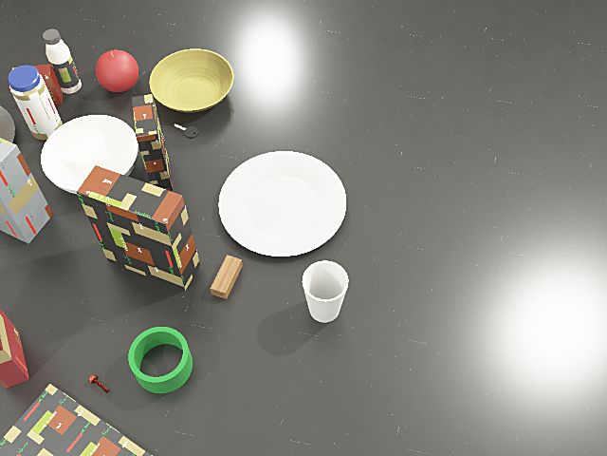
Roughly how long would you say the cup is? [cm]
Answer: Around 10.1 centimetres
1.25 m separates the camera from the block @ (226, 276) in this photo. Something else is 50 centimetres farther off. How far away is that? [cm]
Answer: 175 centimetres
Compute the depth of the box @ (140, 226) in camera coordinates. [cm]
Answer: Around 112.6 centimetres
